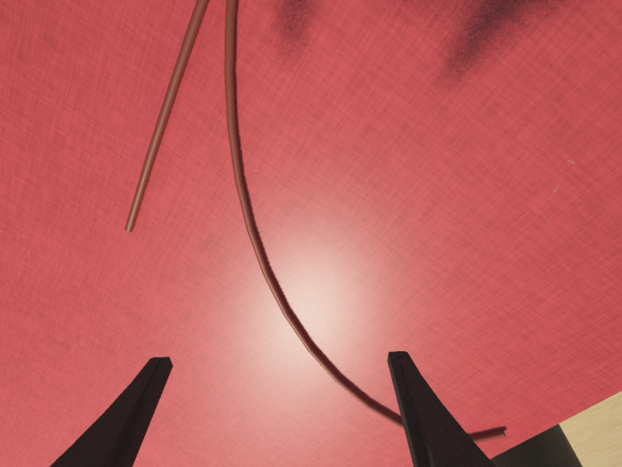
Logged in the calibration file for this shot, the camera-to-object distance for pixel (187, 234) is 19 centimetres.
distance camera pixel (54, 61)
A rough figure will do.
16 centimetres
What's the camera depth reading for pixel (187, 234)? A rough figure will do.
19 centimetres
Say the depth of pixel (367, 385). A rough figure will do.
22 centimetres
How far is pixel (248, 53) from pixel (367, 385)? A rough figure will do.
21 centimetres
